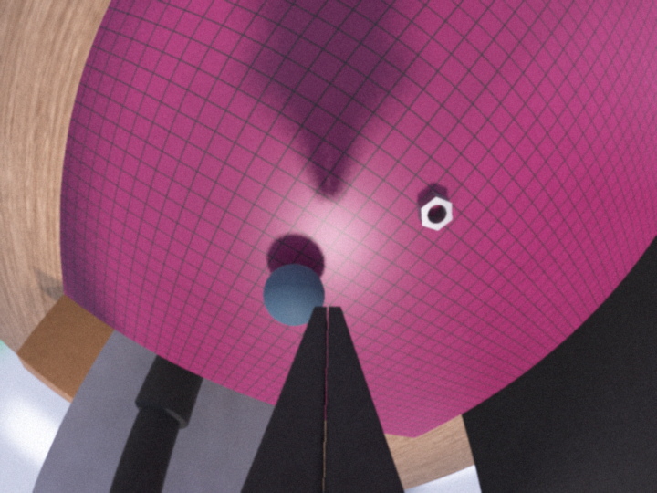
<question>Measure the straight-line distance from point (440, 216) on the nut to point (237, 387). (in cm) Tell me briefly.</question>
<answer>Straight line: 27.2 centimeters.</answer>
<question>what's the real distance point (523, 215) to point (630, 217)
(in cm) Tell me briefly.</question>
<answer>Around 16.2 centimeters.</answer>
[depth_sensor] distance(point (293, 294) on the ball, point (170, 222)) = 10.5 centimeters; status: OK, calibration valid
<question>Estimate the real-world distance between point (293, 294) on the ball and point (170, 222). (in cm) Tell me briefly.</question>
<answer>10.5 centimeters</answer>
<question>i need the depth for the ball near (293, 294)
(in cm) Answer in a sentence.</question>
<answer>The camera is 16.5 centimeters from the ball near (293, 294).</answer>
